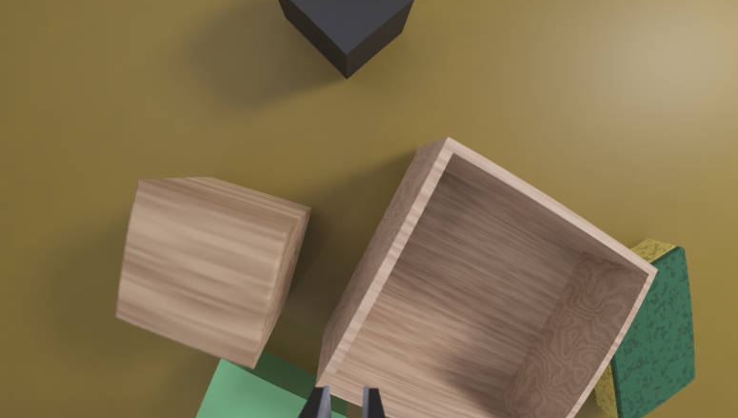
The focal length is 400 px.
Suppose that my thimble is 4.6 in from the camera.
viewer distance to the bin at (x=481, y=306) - 7.9 in
